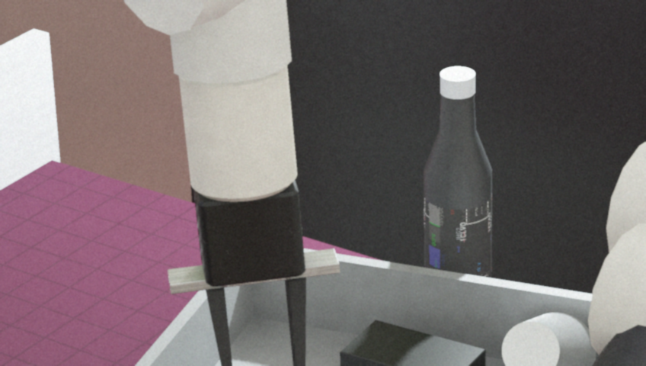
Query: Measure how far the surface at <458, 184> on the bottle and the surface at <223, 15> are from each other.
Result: approximately 34.1 in
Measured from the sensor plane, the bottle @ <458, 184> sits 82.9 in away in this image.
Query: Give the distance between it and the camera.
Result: 82.9 in
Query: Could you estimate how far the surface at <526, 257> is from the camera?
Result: approximately 99 in
